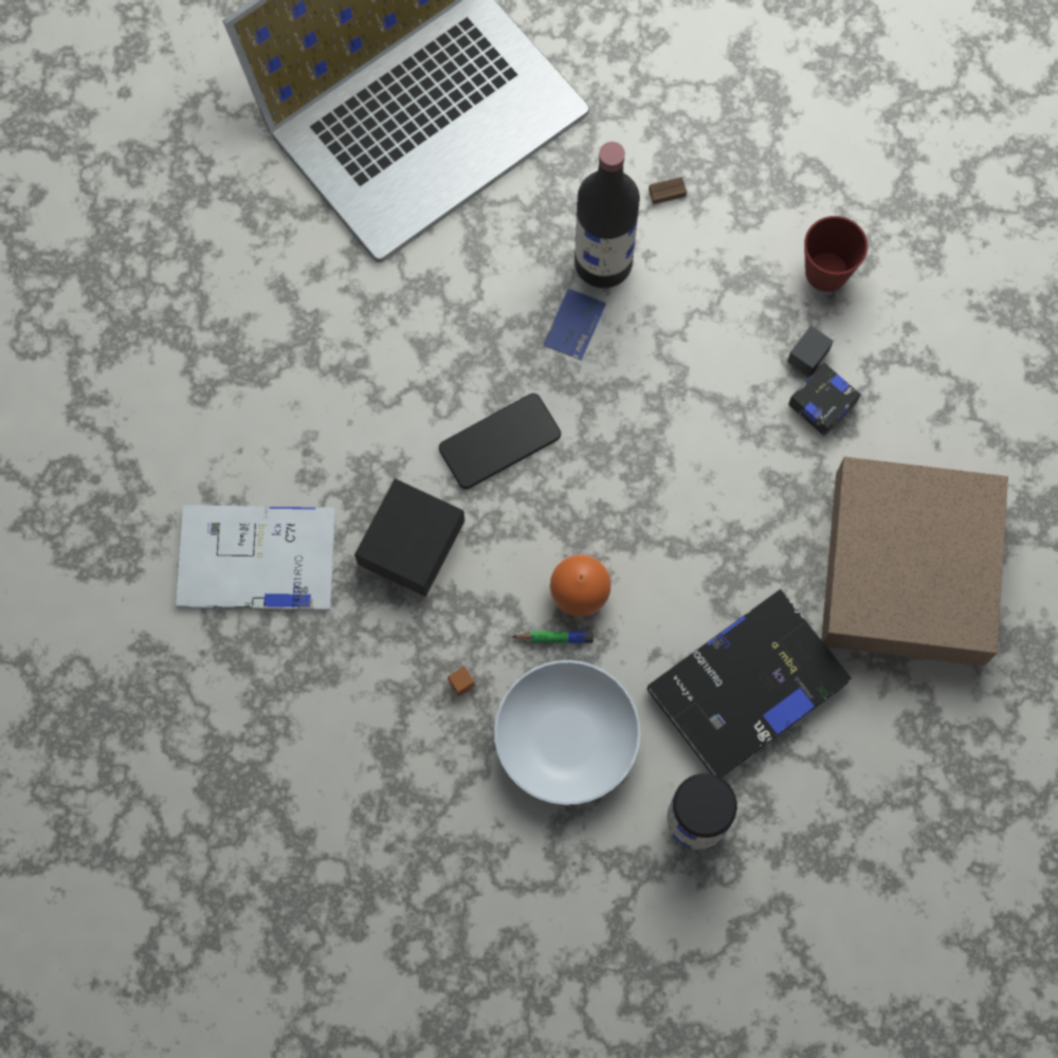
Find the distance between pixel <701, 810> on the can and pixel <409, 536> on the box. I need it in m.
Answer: Around 0.49 metres, point to point.
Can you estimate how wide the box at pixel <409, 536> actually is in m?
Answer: roughly 0.1 metres
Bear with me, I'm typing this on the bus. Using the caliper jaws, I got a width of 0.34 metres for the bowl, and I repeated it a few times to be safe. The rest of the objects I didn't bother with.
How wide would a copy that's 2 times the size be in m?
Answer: It works out to 0.68 metres.
